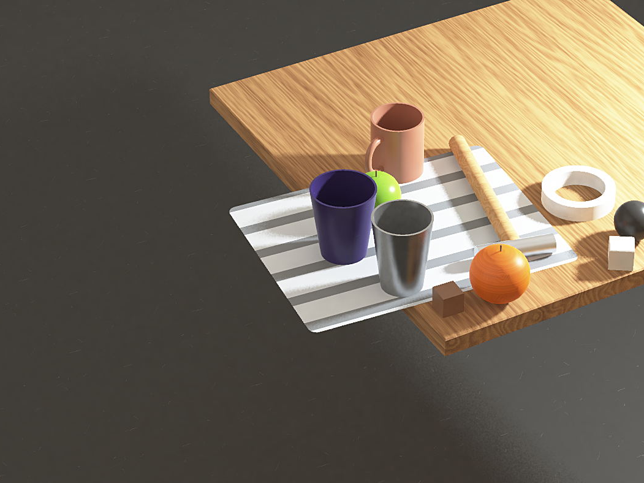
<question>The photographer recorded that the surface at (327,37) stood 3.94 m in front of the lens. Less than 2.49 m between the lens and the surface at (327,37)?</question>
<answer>no</answer>
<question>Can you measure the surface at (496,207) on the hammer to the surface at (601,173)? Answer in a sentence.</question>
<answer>It comes to 0.14 m.</answer>
